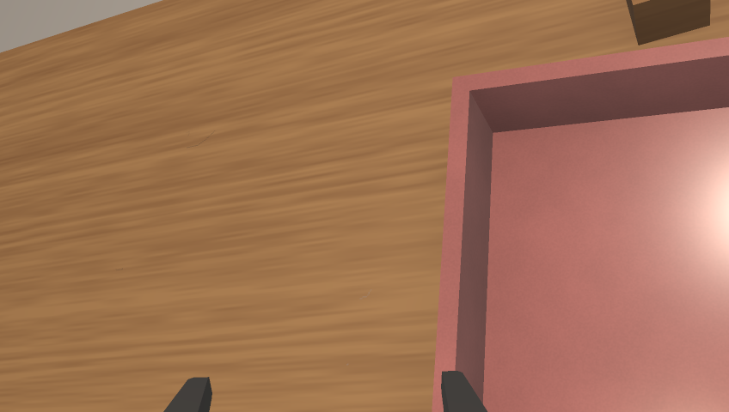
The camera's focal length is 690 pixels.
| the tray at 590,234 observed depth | 24.5 centimeters |
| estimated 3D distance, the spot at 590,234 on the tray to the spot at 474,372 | 6.5 centimeters |
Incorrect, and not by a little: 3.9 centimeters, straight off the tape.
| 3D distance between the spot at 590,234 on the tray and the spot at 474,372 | 3.9 centimeters |
